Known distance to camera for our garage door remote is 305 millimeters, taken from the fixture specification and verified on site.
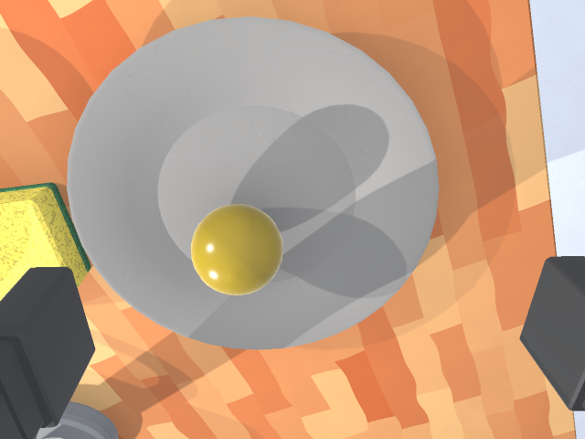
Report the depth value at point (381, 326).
approximately 344 millimeters
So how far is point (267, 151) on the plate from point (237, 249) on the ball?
approximately 67 millimeters
